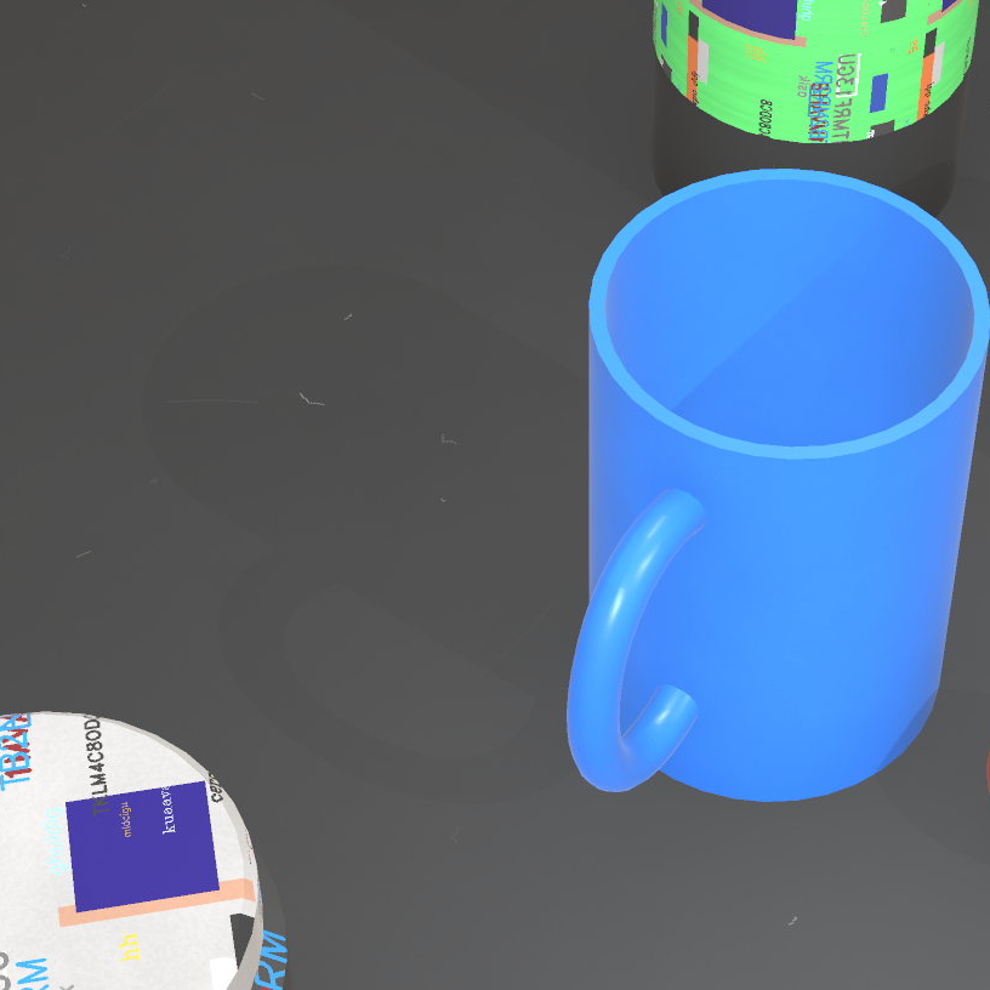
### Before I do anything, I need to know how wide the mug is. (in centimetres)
7.3 centimetres

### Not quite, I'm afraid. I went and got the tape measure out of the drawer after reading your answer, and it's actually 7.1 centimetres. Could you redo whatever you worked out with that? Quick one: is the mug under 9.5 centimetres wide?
yes

